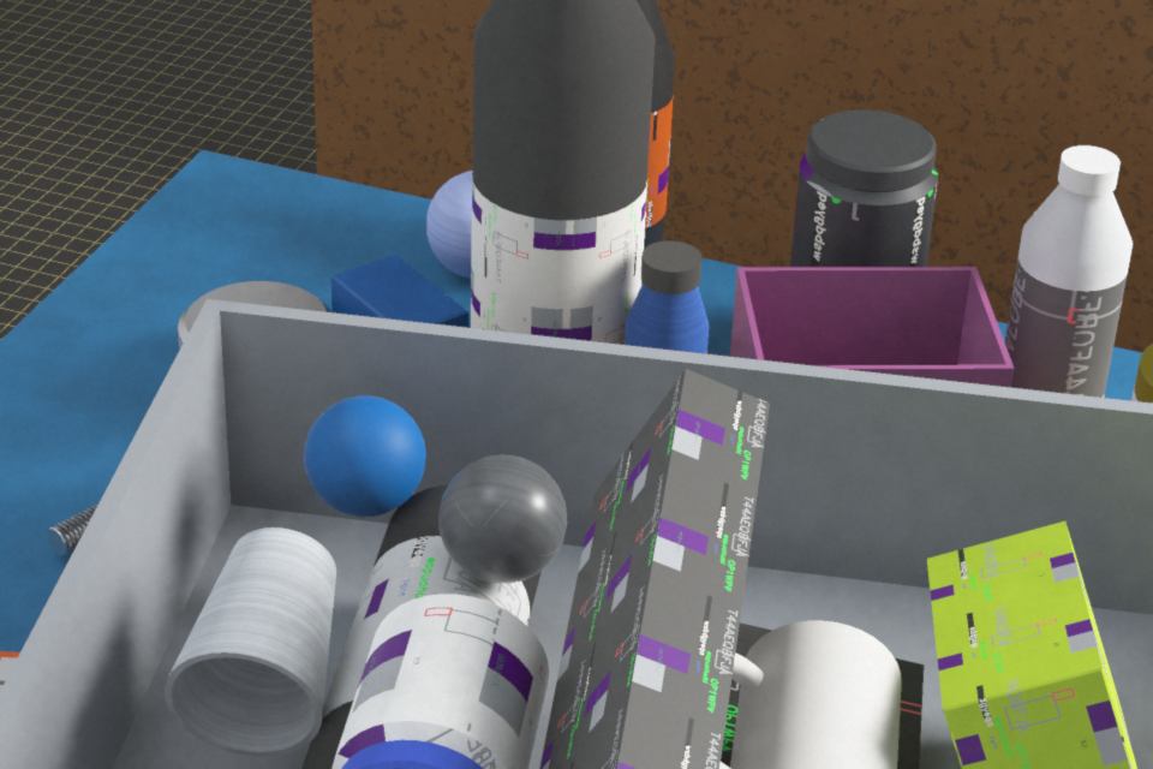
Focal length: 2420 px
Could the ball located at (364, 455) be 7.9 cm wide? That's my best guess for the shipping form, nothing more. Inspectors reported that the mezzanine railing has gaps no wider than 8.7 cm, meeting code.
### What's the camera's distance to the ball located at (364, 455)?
Seen from the camera, the ball located at (364, 455) lies at a depth of 110.4 cm.

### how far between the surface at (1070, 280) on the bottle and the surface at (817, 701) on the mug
The straight-line distance between the surface at (1070, 280) on the bottle and the surface at (817, 701) on the mug is 39.4 cm.

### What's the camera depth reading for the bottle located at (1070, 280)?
The distance between the lens and the bottle located at (1070, 280) is 126.2 cm.

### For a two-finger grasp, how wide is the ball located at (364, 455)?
The span of the ball located at (364, 455) from edge to edge is 5.6 cm.

